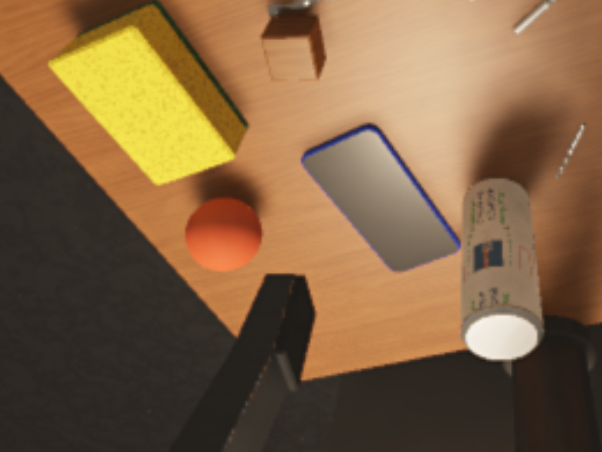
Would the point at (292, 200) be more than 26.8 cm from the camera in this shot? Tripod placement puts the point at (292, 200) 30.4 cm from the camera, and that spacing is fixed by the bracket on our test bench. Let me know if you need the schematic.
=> yes
